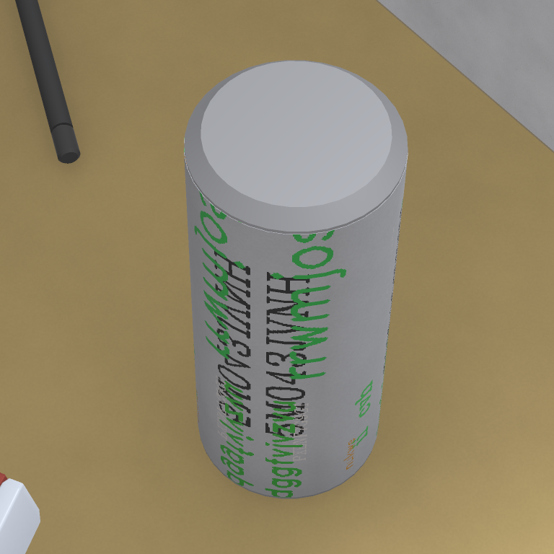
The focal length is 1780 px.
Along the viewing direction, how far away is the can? 418 mm
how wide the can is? 51 mm
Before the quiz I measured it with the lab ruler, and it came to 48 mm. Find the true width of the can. 48 mm
